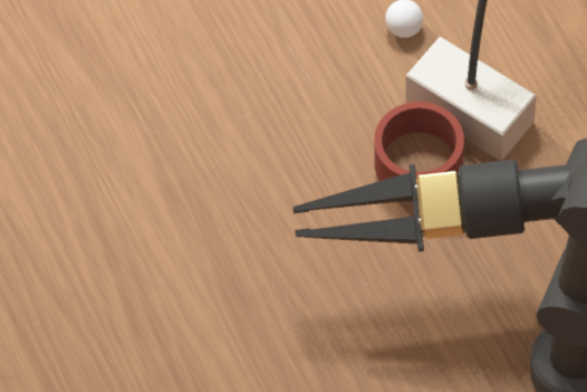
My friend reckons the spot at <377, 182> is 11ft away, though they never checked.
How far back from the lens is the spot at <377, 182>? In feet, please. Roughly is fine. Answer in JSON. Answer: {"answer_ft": 10}
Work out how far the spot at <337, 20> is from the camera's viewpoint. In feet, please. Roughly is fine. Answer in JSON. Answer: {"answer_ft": 11}
